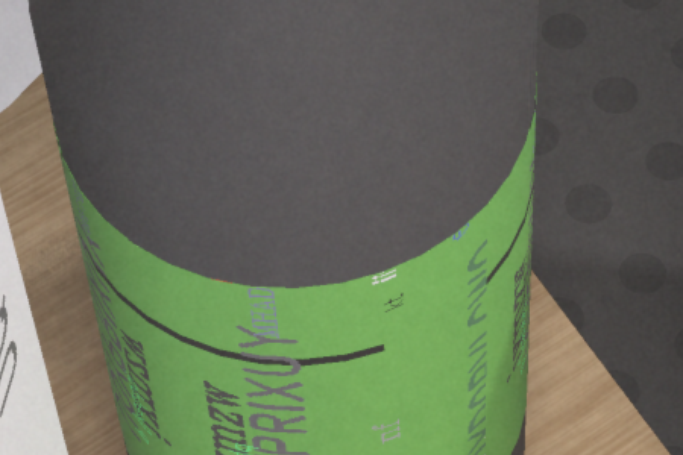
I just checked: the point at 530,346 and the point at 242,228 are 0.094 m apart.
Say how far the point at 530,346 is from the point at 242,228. The answer is 0.094 m.
